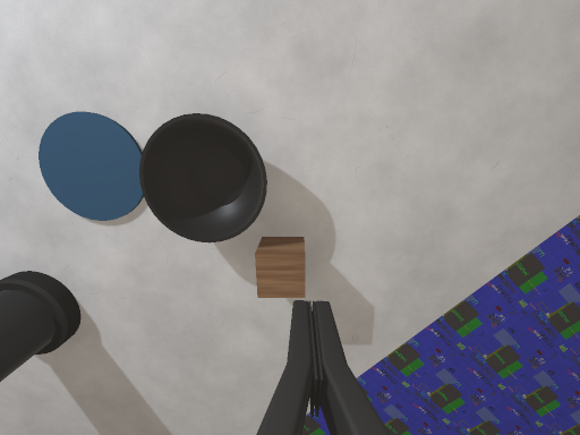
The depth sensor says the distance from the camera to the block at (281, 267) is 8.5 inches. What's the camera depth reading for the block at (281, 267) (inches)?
8.5 inches
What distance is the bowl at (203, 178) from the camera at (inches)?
About 9.3 inches
